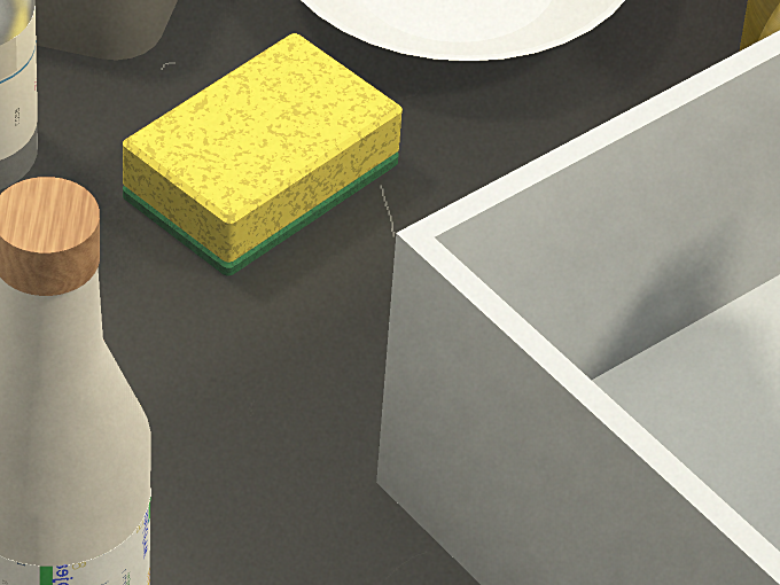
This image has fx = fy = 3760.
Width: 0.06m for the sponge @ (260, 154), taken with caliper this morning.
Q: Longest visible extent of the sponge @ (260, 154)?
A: Approx. 0.09m.
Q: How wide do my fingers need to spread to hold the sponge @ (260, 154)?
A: 0.06m.
